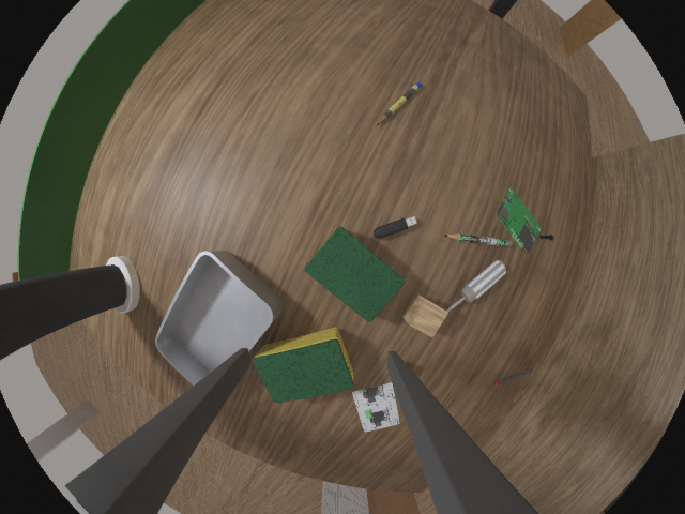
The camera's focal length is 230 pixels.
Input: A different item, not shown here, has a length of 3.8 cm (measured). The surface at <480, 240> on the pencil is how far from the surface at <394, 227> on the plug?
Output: 11.3 cm
